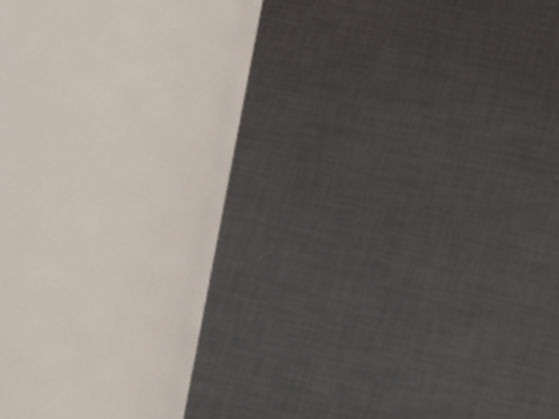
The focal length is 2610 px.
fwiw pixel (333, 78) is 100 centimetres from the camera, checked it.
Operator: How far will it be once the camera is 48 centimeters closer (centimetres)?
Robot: 52 centimeters
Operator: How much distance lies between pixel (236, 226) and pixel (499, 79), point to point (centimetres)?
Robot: approx. 11.9 centimeters
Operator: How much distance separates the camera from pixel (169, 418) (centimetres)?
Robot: approx. 52 centimeters
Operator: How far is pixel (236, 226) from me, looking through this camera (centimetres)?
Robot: approx. 96.3 centimeters
